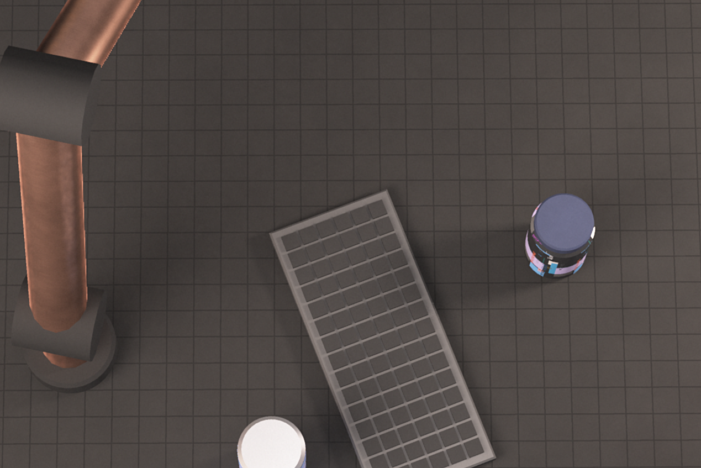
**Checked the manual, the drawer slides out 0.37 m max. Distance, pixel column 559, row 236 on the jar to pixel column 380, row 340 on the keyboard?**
0.22 m.

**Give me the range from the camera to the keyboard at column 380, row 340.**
2.9 m.

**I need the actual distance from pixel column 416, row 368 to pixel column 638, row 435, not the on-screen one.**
0.23 m.

